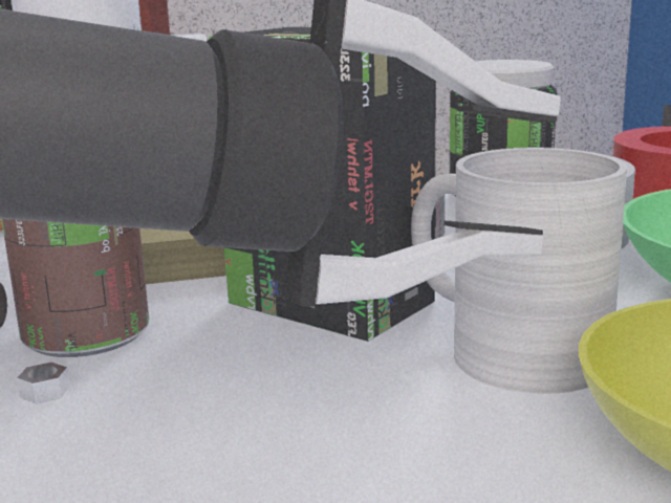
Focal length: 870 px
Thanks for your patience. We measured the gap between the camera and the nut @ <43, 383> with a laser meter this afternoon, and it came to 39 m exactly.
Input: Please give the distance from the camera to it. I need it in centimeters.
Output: Roughly 39 centimetres. The 39 m figure must have the wrong number or unit.
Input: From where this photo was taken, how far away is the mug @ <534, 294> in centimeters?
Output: roughly 37 centimetres
